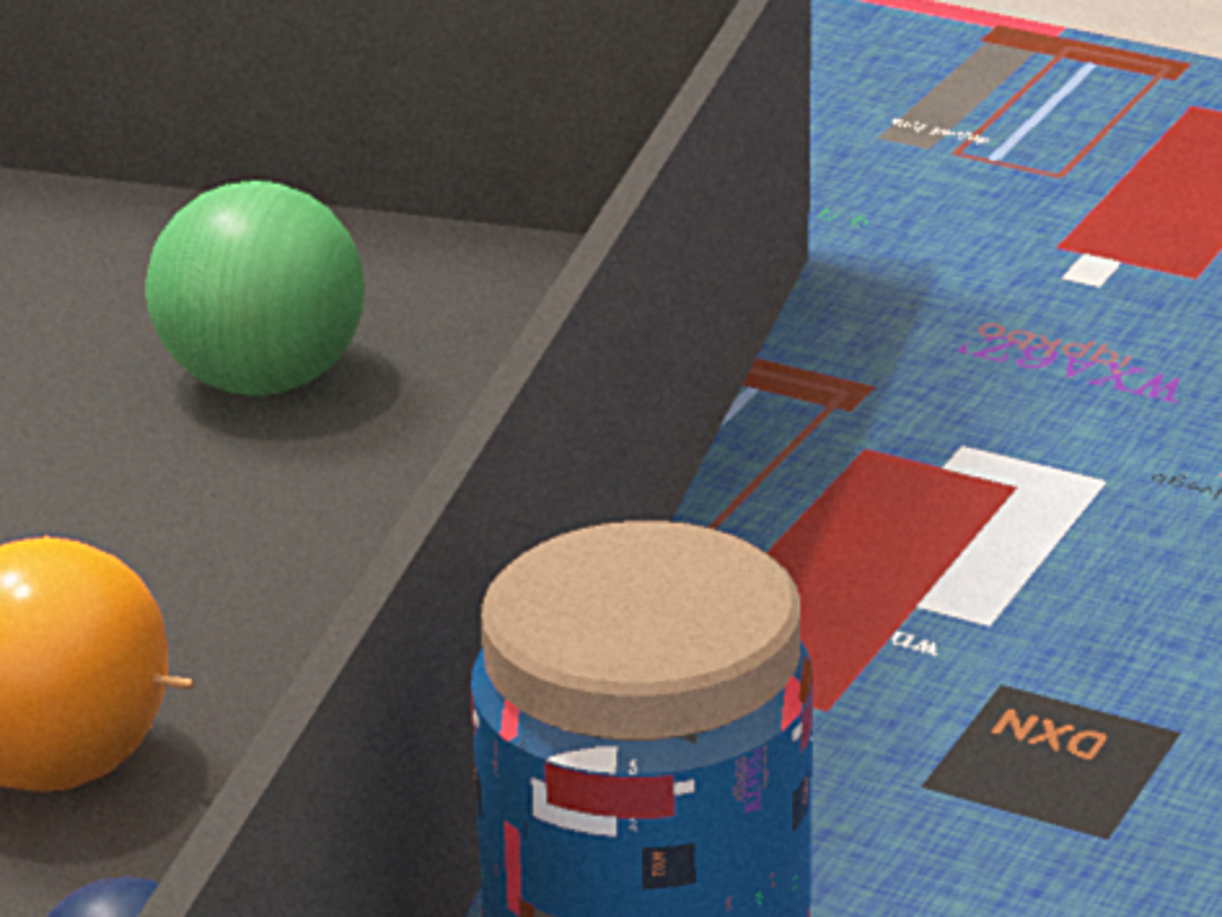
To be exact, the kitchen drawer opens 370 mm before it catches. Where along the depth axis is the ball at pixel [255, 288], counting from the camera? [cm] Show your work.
Actual span: about 6.5 cm
Edges: (148, 288), (363, 288)
Apparent span = 363 - 148 = 215 px
Focal length: about 3460 px
Distance = focal length * actual span / apparent span = 3460 * 6.5 / 215 = 104.6 cm
